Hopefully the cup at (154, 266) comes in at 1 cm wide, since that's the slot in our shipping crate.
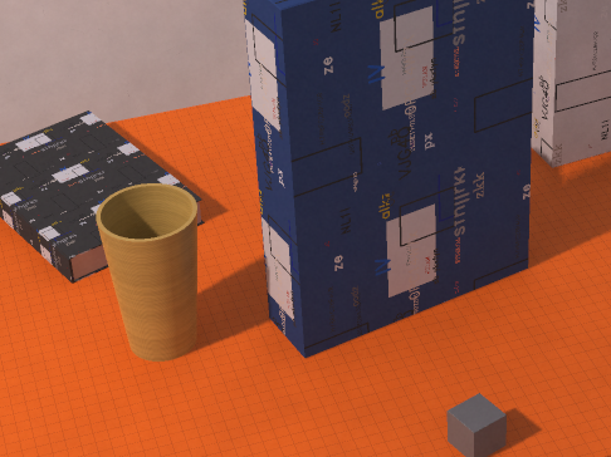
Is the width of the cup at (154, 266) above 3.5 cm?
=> Yes.
